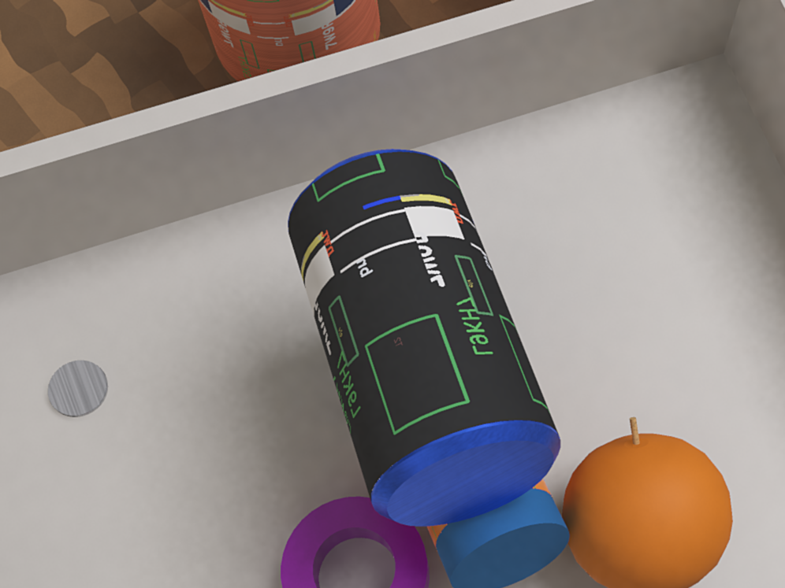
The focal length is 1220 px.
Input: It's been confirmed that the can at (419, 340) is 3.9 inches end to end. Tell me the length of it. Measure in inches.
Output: 3.9 inches
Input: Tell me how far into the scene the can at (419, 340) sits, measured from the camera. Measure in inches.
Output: ~11.6 inches
